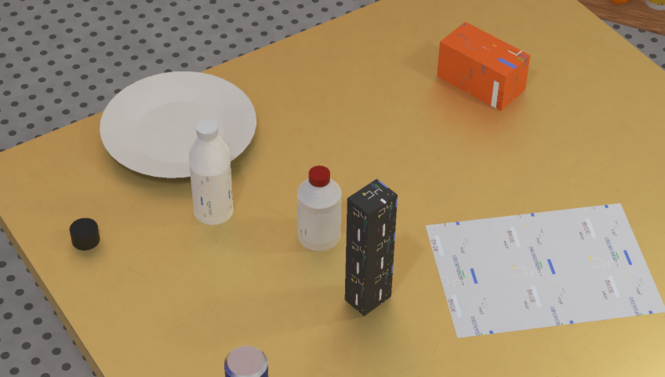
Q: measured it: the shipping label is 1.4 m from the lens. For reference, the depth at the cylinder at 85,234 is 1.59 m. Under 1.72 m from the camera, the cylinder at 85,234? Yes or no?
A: Yes
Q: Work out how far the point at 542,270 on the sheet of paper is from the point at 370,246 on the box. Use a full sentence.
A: Measured in 3D, the distance from the point at 542,270 on the sheet of paper to the point at 370,246 on the box is 0.25 m.
